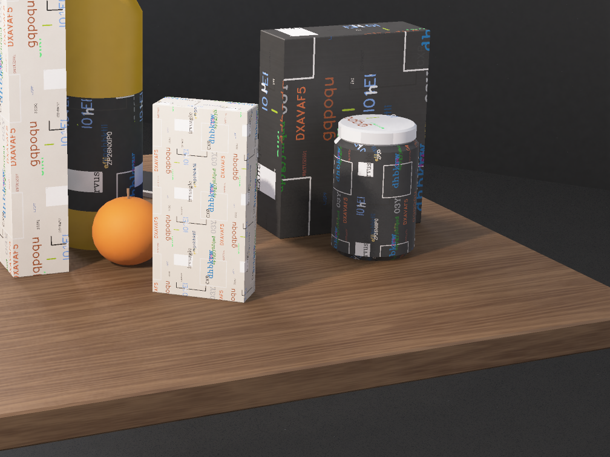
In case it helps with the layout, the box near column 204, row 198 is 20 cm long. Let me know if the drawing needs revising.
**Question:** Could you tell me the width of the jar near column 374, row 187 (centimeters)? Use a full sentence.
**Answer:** Measured across, the jar near column 374, row 187 comes to 9 cm.

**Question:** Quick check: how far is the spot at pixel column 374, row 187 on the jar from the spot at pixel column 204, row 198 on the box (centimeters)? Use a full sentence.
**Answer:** Between the spot at pixel column 374, row 187 on the jar and the spot at pixel column 204, row 198 on the box, the distance is 22 cm.

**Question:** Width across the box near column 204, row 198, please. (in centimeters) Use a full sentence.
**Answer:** The box near column 204, row 198 measures 10 cm across.

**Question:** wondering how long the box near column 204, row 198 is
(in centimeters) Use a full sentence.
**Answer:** The overall length of the box near column 204, row 198 works out to 20 cm.

